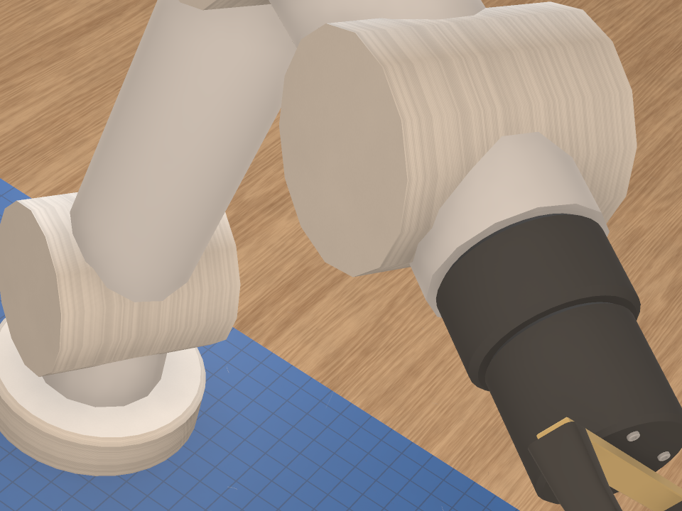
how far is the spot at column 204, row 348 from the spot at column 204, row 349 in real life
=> Around 1 mm.
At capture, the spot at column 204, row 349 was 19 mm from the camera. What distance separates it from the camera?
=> 19 mm can't be right. It looks like about 1224 mm.
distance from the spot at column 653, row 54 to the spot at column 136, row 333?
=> Around 2303 mm.
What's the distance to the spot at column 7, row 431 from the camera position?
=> Around 1115 mm.
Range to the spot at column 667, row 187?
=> Around 2924 mm.
